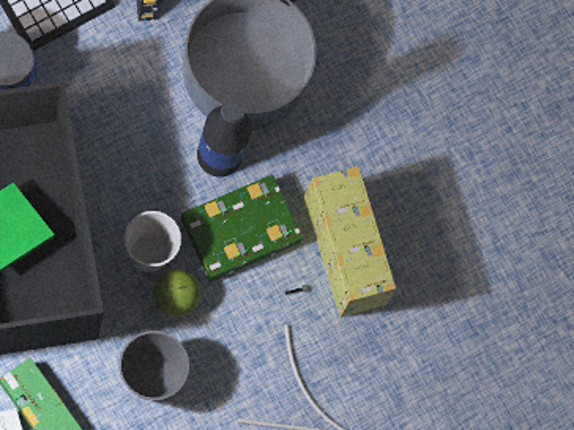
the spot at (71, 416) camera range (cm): 389
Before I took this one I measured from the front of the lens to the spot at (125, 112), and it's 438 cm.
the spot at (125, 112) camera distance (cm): 438
